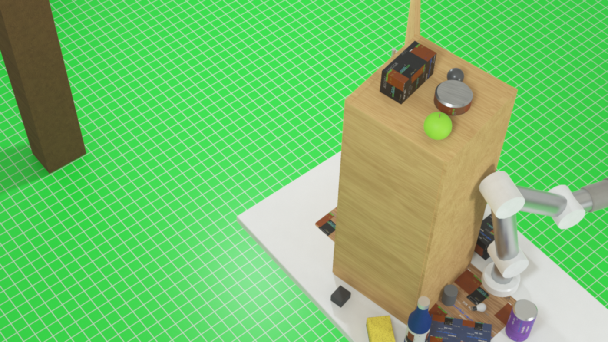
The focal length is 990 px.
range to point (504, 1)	4.5 meters
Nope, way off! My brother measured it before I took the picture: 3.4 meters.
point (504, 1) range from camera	3.4 meters
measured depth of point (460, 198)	1.8 meters
